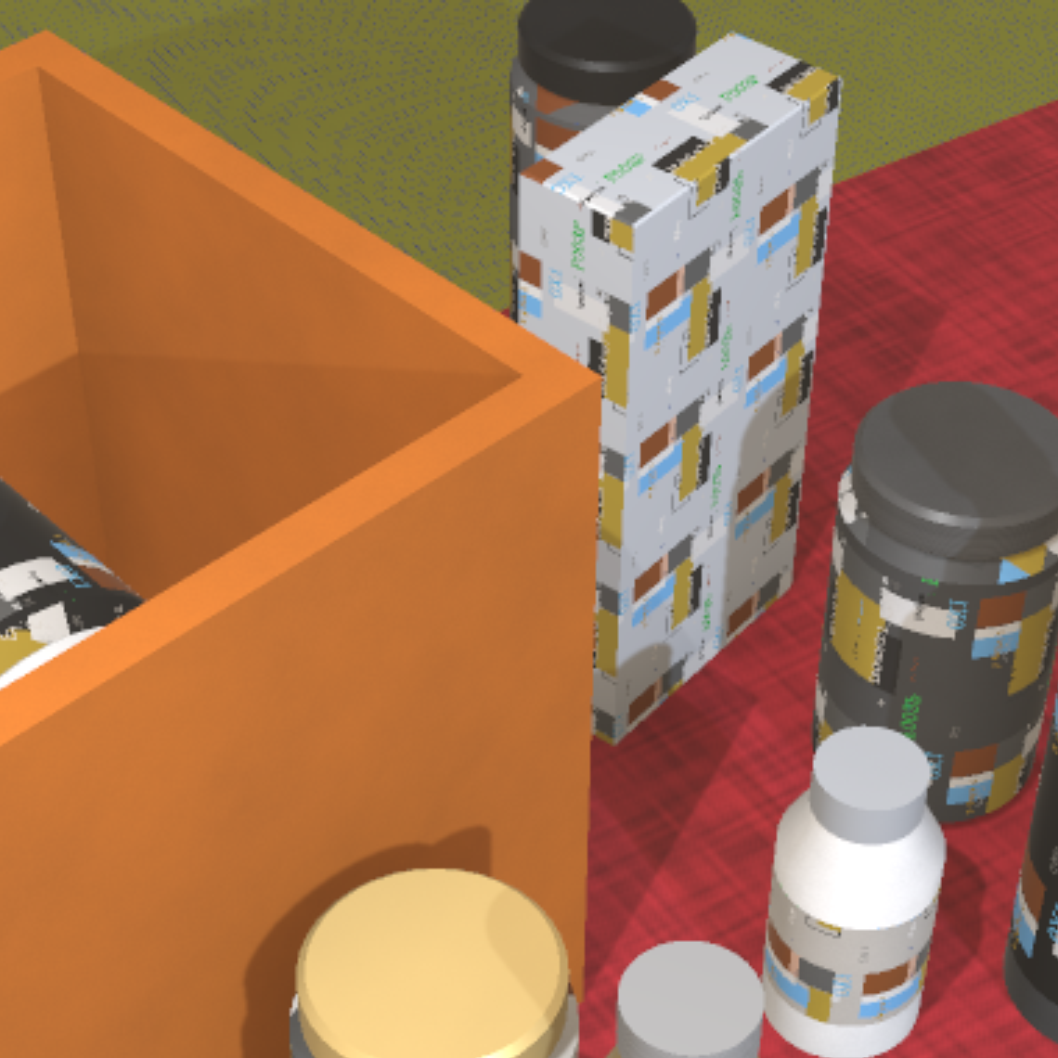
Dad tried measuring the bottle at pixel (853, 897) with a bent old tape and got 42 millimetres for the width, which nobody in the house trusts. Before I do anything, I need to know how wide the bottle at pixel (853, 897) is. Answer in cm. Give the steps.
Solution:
Depth ≈ 69.4 cm
Endpoints: (771, 882), (937, 903)
Size in the image = sqrt((937 - 771)^2 + (903 - 882)^2) = 167 px
Focal length ≈ 2640 px
Real size = depth * size in the image / focal length = 69.4 * 167 / 2640 = 4.4 cm
